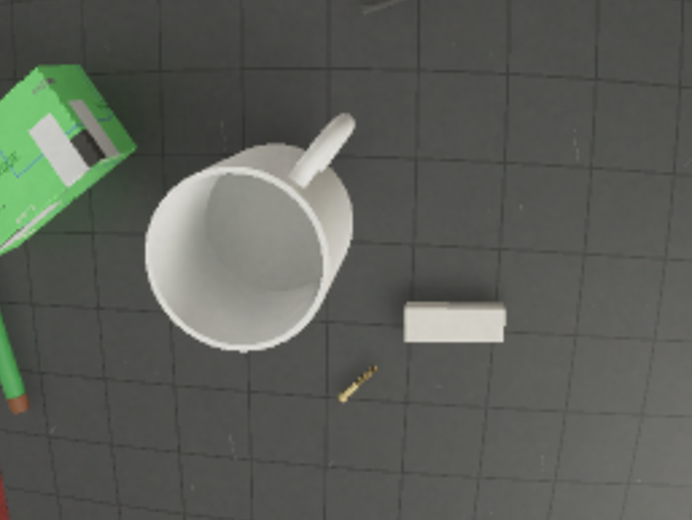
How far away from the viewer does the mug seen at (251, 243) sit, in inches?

18.1 in from the camera.

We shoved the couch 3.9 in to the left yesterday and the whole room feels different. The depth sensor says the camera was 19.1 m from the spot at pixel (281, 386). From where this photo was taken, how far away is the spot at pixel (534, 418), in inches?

18.5 in or so.

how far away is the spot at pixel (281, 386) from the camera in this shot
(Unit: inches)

It looks closer to 19.1 in, so I'd double-check that 19.1 m.

